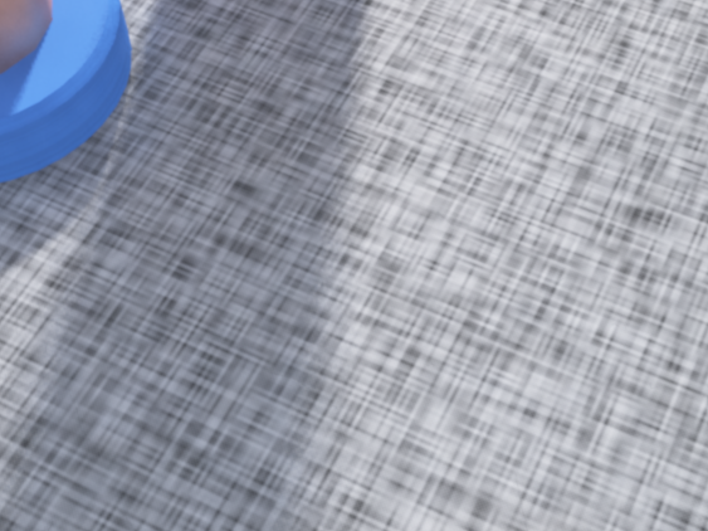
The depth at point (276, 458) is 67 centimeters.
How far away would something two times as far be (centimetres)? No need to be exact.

Going by the figure you gave, it's 134 centimeters.

